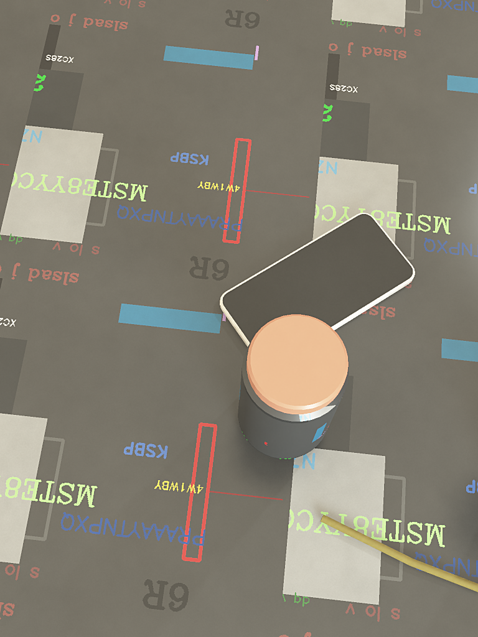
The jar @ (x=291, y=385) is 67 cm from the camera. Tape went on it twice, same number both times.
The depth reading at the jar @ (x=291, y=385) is 67 cm.
